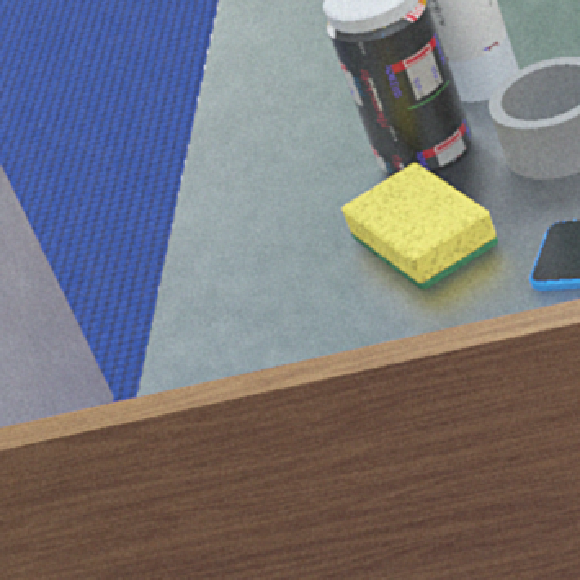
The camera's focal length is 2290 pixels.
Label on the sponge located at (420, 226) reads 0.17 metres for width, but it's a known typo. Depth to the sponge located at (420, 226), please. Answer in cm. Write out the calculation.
Actual size ~ 8.0 cm
Edge pixels: (375, 253), (465, 197)
Size in the image = sqrt((465 - 375)**2 + (253 - 197)**2) = 106 px
Depth = focal length * actual size / size in the image = 2290 * 8.0 / 106 = 172.8 cm
